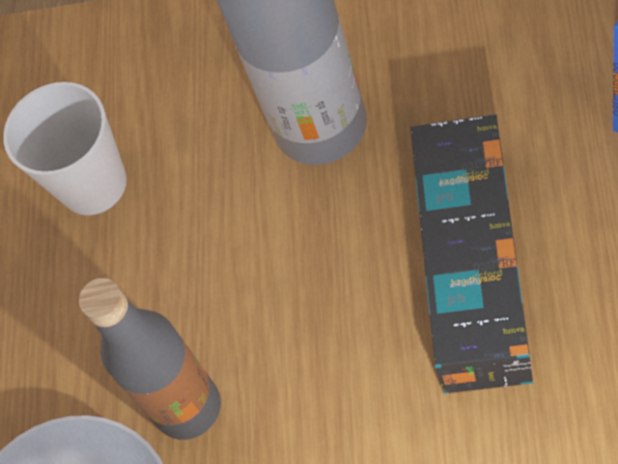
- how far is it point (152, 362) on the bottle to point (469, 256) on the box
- 27 centimetres
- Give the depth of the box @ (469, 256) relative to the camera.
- 111.5 centimetres
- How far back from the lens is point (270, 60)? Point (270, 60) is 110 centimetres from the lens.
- 110 centimetres
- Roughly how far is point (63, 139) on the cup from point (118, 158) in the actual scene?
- 6.2 centimetres
